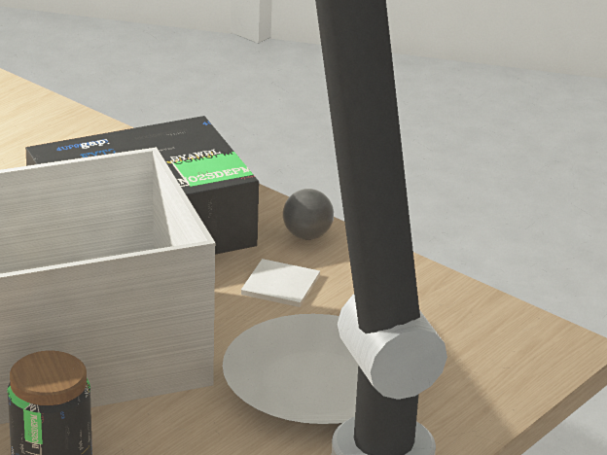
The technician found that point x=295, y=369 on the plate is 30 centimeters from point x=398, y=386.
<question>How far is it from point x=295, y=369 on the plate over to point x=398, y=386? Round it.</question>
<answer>The direct distance between point x=295, y=369 on the plate and point x=398, y=386 works out to 30 centimeters.</answer>
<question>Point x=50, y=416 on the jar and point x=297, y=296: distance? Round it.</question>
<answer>The distance from point x=50, y=416 on the jar to point x=297, y=296 is 49 centimeters.</answer>
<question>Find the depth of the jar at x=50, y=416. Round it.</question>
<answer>Along the camera's viewing axis, the jar at x=50, y=416 is 212 centimeters out.</answer>
